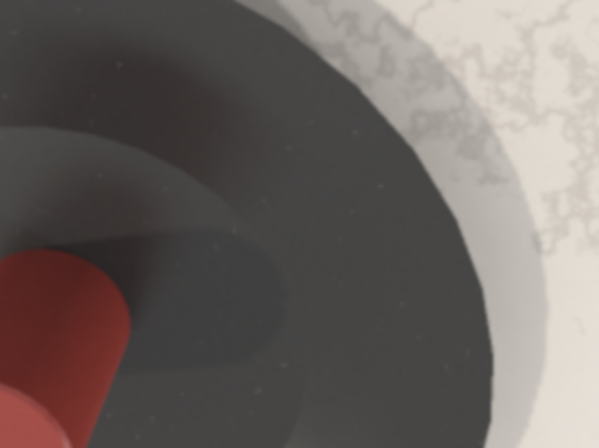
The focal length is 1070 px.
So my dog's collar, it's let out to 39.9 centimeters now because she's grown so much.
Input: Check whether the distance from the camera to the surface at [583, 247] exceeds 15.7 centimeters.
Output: yes
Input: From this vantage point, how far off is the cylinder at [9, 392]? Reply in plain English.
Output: I'd estimate 20 centimeters.
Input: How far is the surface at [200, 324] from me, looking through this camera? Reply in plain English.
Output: Estimated at 25.4 centimeters.
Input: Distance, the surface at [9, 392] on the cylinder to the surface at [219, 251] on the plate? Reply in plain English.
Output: About 6.2 centimeters apart.
